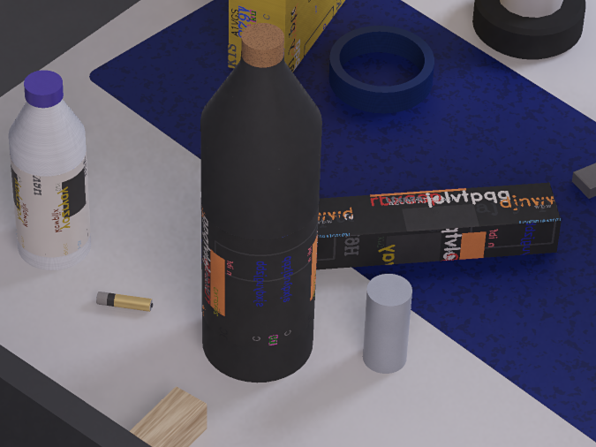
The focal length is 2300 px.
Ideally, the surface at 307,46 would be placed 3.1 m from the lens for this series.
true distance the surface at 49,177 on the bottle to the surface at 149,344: 0.15 m
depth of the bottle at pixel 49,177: 1.81 m
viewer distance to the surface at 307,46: 2.08 m
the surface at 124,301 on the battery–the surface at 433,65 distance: 0.38 m
